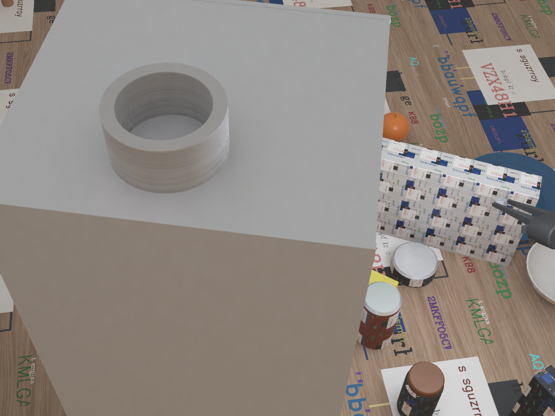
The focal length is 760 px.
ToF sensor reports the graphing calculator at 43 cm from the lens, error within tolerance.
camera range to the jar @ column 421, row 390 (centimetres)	115.2
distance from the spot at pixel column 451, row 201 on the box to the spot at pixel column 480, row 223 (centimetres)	7
